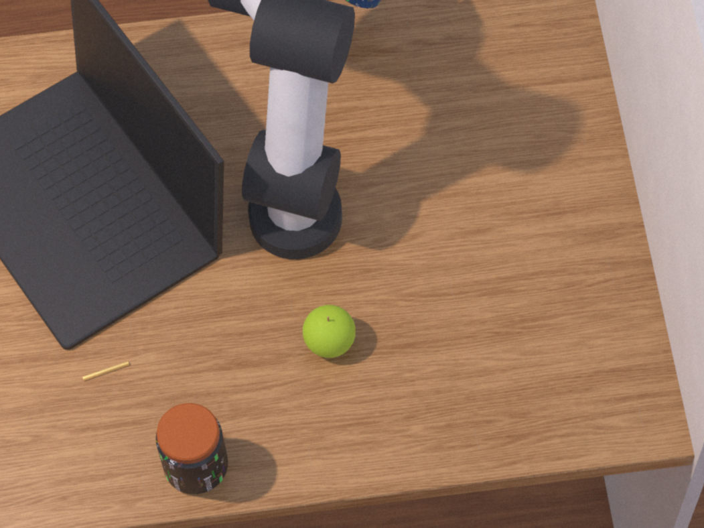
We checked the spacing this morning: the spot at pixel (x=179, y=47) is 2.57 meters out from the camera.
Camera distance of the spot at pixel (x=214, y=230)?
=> The depth is 2.38 meters.
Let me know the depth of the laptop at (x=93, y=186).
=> It's 2.46 meters away.
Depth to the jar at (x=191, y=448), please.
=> The depth is 2.2 meters.
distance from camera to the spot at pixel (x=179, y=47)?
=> 2.57 meters from the camera.
